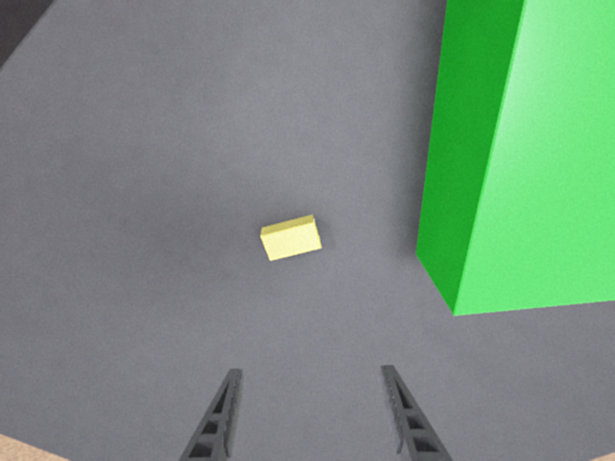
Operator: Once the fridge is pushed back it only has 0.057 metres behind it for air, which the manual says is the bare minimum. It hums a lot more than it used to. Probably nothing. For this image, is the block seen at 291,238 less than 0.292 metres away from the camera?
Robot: Yes.
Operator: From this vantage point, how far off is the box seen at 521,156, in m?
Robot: 0.157 metres.
